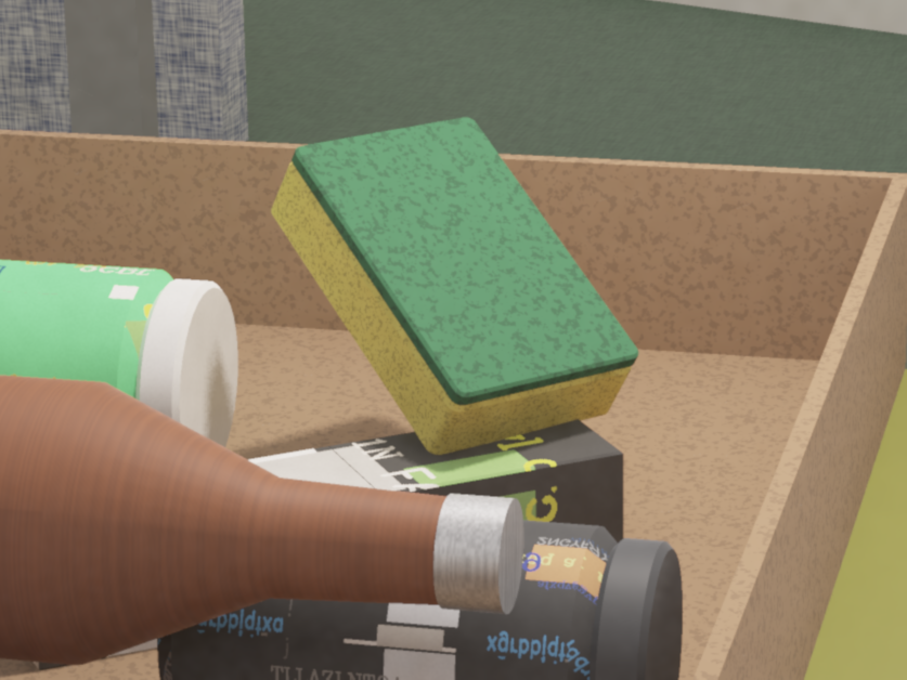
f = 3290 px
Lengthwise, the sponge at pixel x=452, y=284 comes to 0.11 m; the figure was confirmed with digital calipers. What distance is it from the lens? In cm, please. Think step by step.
Real size = 11.0 cm, as given
Endpoints: (359, 135), (549, 426)
Size in pixels = sqrt((549 - 359)^2 + (426 - 135)^2) = 348 px
Distance from the camera = focal length * real size / size in pixels = 3290 * 11.0 / 348 = 104.0 cm
